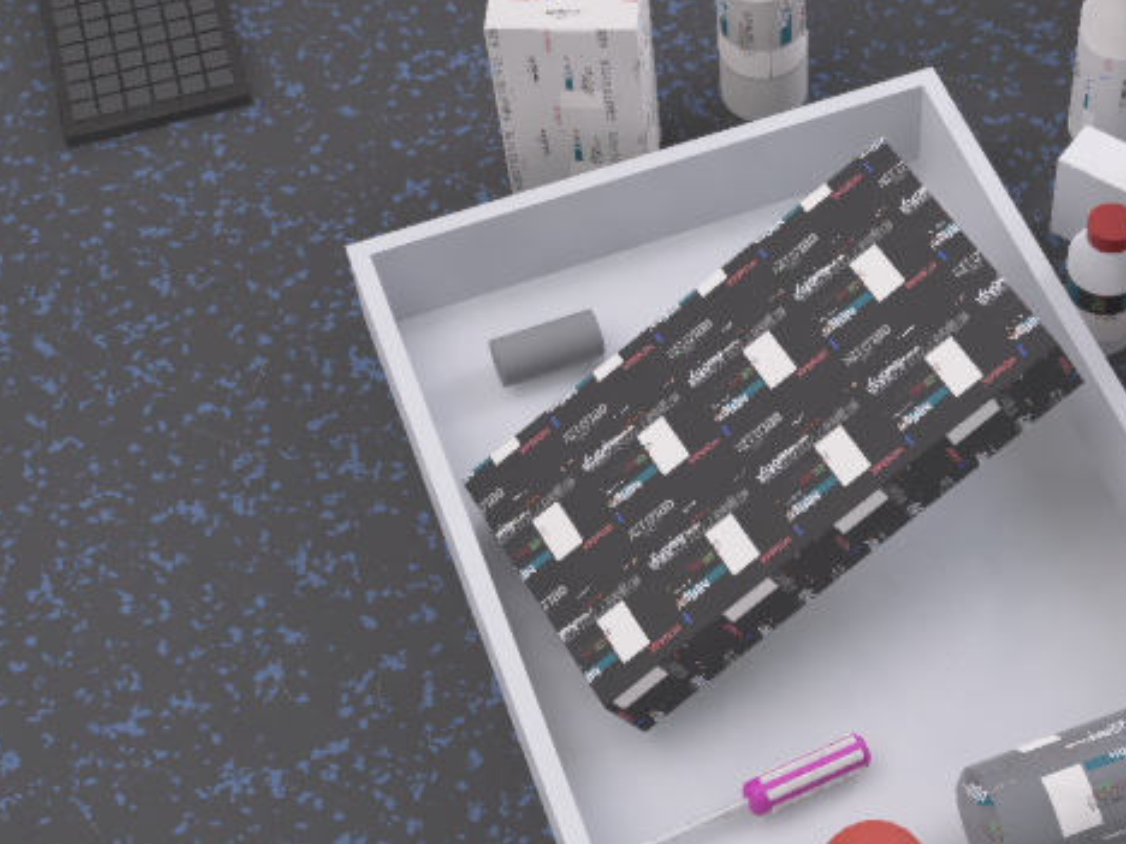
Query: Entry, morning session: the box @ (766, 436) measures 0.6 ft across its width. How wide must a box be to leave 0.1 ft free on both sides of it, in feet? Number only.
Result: 0.8
